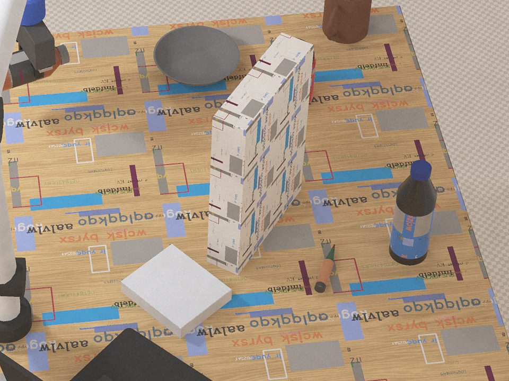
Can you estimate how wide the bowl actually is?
roughly 14 cm
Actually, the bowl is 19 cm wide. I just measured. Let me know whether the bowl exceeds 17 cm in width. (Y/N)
Y
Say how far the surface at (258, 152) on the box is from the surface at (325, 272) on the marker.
roughly 32 cm
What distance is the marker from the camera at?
roughly 365 cm
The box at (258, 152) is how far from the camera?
roughly 348 cm
